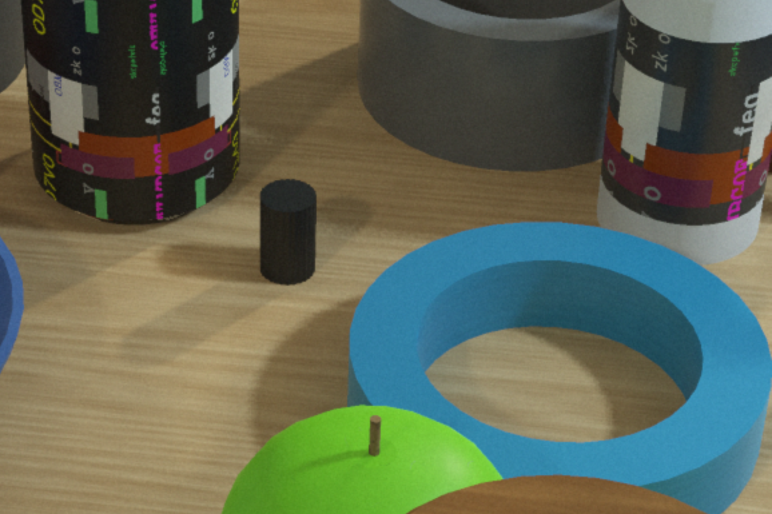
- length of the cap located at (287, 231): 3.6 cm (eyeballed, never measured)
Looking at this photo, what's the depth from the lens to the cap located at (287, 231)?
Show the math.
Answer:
True size ~ 3.1 cm
Edge pixels: (287, 179), (287, 285)
Size in the image = 285 - 179 = 106 px
Focal length ~ 2290 px
Depth = focal length * true size / size in the image = 2290 * 3.1 / 106 = 67.0 cm
